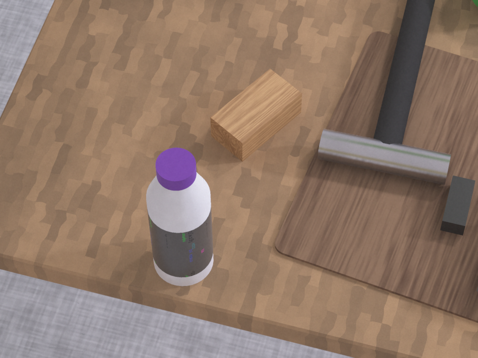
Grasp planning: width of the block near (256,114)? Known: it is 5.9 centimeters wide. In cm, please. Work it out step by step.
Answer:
True size = 5.9 cm (from the question)
So the width is 5.9 cm.
